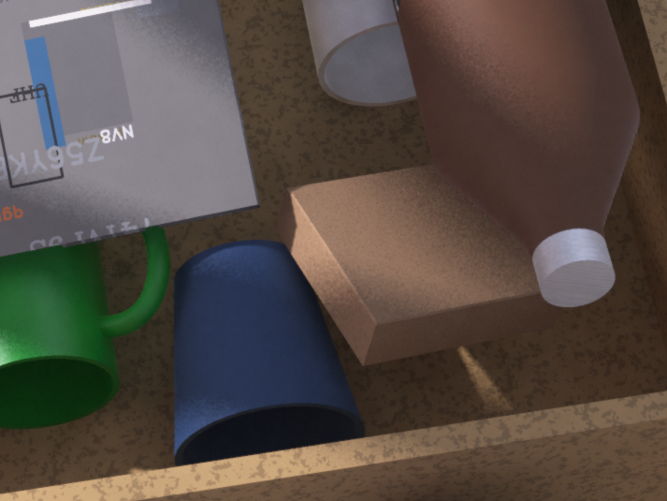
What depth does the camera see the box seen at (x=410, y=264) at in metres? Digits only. 1.098
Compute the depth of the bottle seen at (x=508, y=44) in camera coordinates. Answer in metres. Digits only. 1.034
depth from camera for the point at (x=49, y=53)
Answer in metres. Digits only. 1.106
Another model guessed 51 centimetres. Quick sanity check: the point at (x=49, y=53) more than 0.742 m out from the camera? yes
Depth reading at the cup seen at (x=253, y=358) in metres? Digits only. 1.082
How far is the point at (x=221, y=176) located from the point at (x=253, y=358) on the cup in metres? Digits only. 0.082
